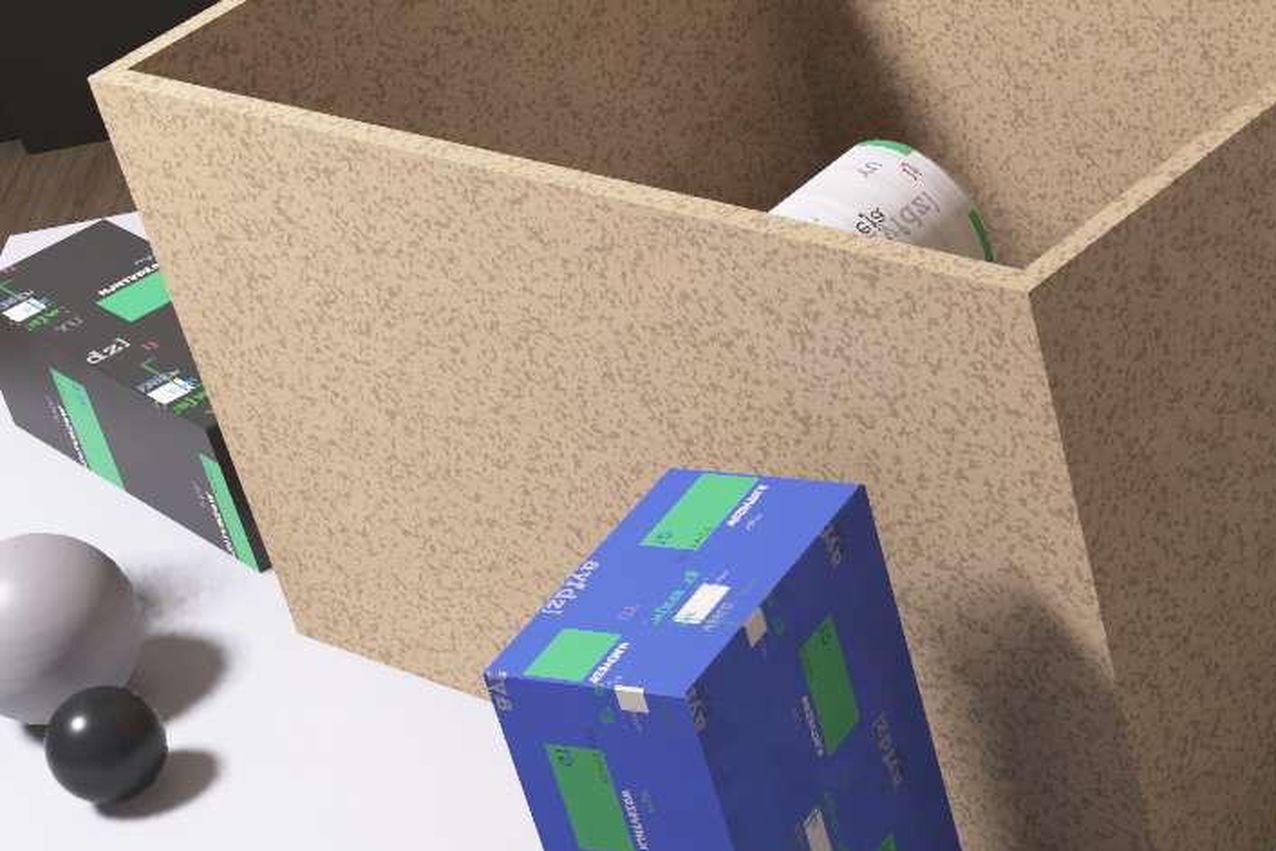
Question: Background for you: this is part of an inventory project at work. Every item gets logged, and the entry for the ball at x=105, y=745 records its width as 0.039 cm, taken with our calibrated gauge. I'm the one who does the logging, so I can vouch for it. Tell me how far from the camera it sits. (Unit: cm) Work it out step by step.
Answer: 0.039 cm can't be right, so I'll go by the picture.
True size ≈ 3.9 cm
Edges: (44, 745), (167, 745)
Size in the image = 167 - 44 = 123 px
Focal length ≈ 3630 px
Depth = focal length × true size / size in the image = 3630 × 3.9 / 123 = 115.1 cm
